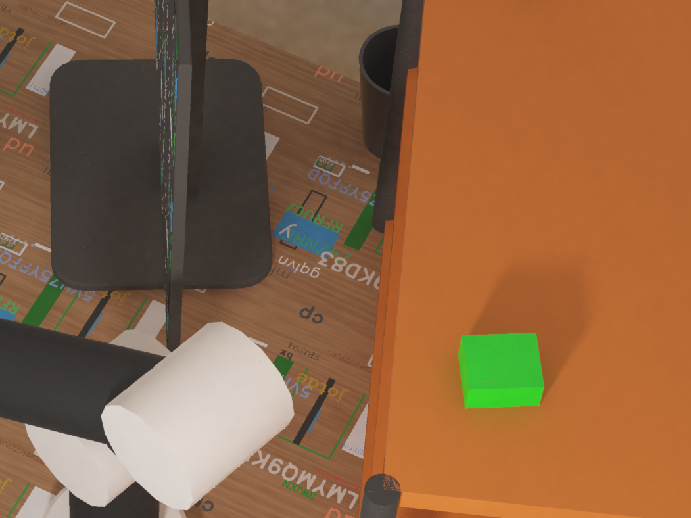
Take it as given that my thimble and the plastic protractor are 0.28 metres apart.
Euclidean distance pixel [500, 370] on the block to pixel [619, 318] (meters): 0.09
